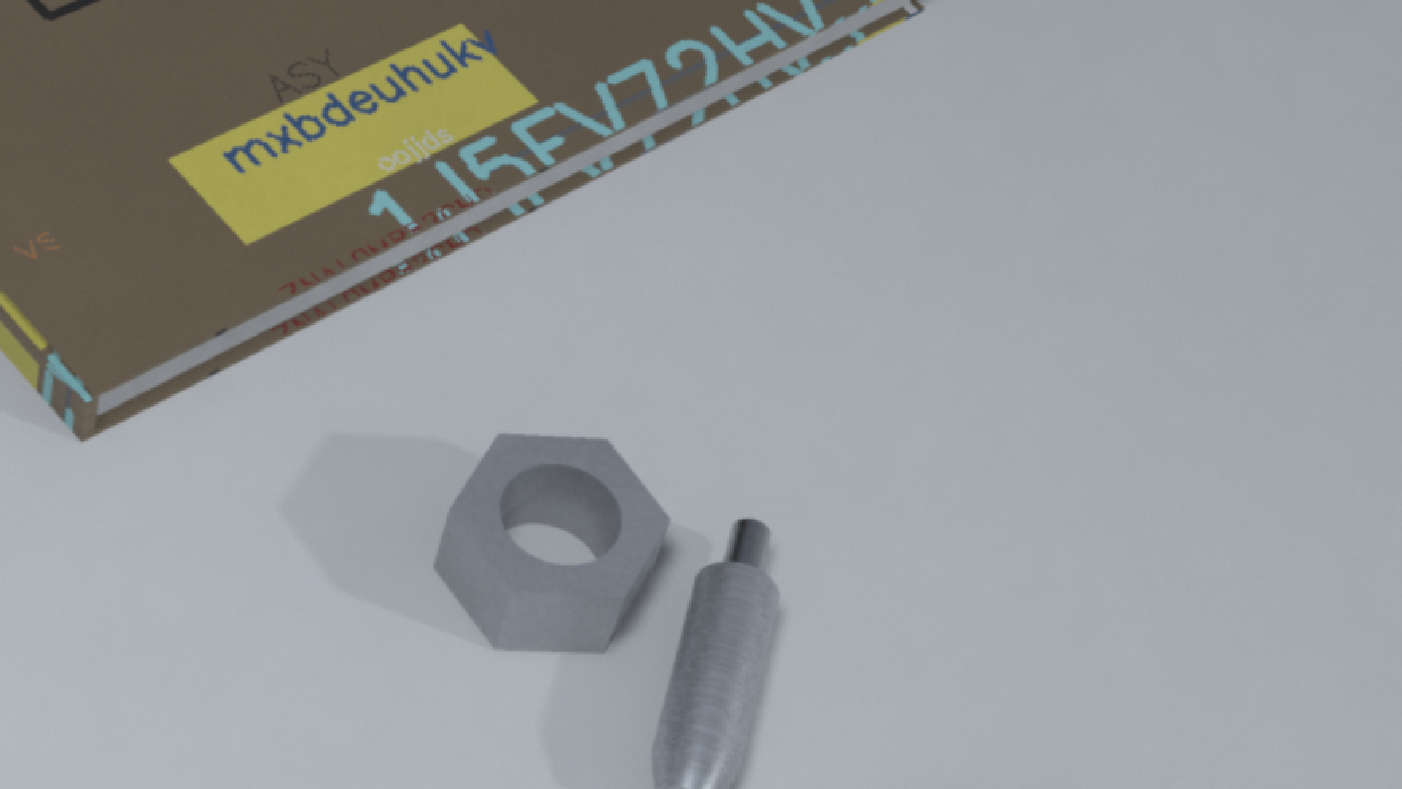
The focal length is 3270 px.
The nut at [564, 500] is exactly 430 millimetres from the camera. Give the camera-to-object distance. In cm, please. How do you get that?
Distance from the camera = 43.0 cm, as given
So the depth is 43.0 cm.
